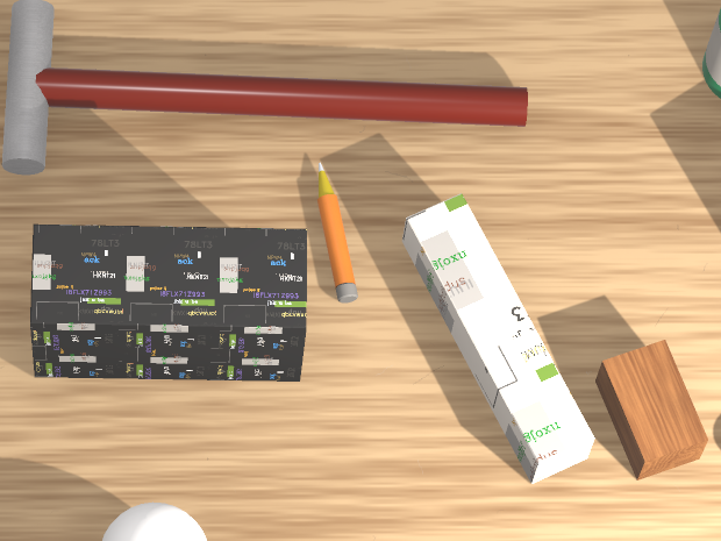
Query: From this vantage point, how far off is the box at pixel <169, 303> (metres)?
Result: 2.11
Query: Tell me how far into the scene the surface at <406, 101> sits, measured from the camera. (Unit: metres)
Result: 2.24
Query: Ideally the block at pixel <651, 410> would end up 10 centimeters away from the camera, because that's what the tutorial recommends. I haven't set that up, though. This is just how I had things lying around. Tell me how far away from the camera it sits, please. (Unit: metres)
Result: 2.16
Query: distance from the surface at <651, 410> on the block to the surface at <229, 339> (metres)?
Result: 0.26
